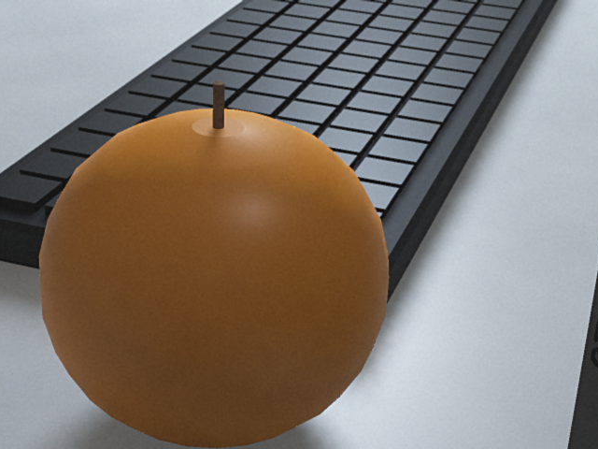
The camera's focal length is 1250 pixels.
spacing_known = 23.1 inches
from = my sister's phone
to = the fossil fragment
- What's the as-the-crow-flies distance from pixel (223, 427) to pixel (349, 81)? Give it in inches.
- 9 inches
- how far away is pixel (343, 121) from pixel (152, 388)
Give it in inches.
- 7.6 inches
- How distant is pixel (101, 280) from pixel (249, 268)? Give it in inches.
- 1.2 inches
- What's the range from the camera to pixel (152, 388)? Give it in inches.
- 10.2 inches
